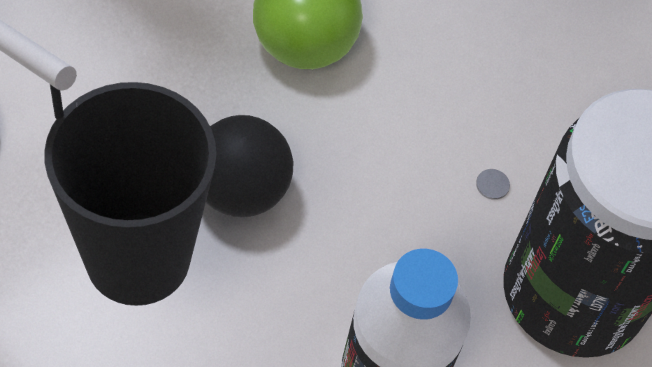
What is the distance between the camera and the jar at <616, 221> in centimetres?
Roughly 60.8 cm.
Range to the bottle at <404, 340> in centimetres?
62.1 cm.
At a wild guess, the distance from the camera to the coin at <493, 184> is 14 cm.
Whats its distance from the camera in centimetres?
I'd estimate 78.1 cm.
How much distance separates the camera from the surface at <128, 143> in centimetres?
Roughly 58.3 cm from the viewpoint.
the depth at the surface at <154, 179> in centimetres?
Depth: 60.3 cm.
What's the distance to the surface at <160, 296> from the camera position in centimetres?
60.5 cm.
